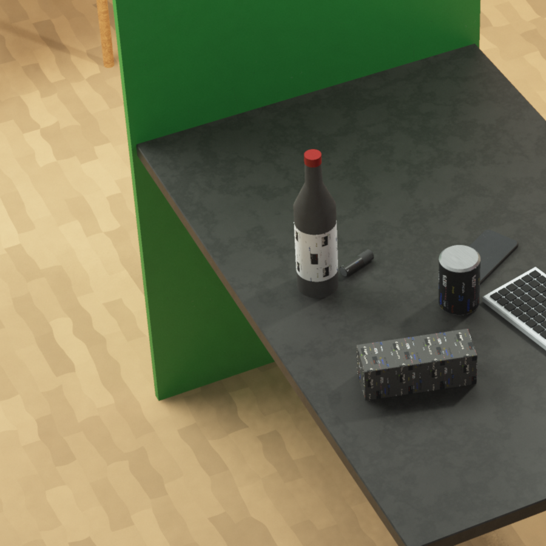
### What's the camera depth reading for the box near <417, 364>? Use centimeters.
374 cm

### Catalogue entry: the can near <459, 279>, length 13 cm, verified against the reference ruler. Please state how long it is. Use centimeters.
13 cm

